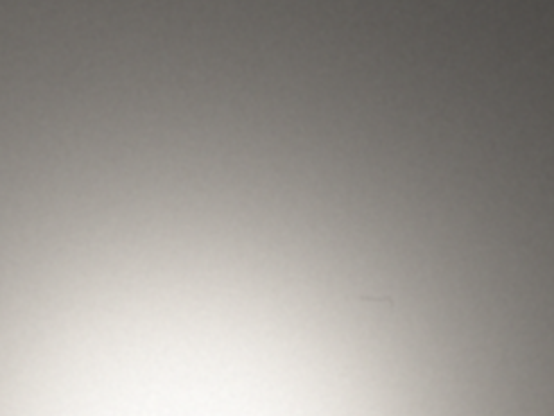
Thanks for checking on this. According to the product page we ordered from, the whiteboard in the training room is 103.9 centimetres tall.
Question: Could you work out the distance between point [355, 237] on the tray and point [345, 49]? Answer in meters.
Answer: My estimate is 0.028 meters.

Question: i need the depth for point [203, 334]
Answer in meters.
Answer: Looks like 0.127 meters.

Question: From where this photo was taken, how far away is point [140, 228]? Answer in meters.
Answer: That's 0.135 meters.

